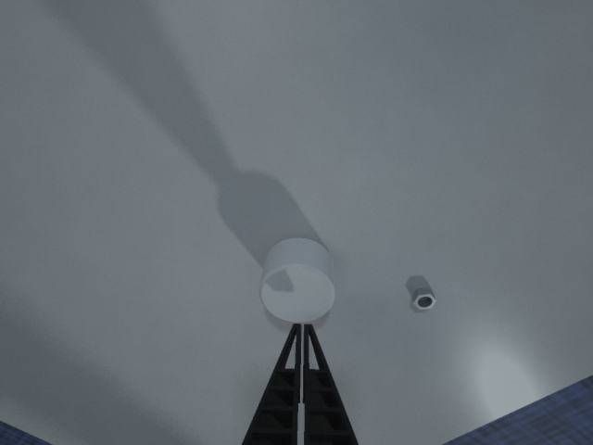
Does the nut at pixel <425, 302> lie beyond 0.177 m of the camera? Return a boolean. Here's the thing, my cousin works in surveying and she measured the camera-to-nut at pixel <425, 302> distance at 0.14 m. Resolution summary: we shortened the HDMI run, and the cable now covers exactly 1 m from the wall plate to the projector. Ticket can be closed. false
